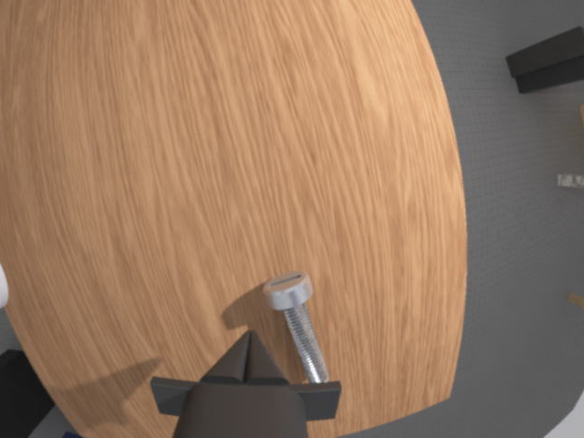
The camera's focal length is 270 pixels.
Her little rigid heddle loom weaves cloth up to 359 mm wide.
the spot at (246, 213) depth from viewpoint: 218 mm
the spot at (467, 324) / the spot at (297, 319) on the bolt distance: 1597 mm
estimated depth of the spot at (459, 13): 1021 mm
